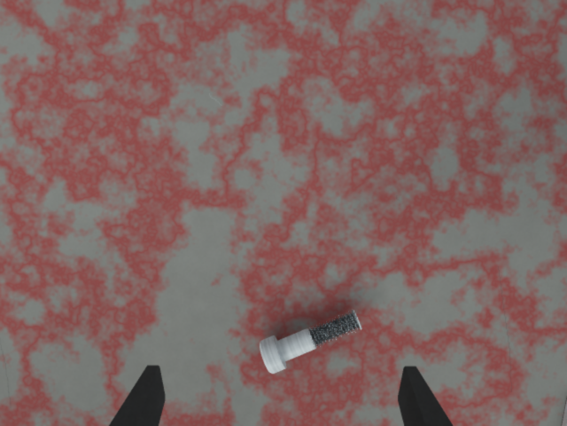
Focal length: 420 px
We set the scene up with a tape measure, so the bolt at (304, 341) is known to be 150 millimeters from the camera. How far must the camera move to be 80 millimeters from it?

It works out to 70 millimeters.

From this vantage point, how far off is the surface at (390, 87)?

It's 154 millimeters away.

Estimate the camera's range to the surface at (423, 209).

157 millimeters from the camera.

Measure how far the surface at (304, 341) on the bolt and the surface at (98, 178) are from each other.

96 millimeters

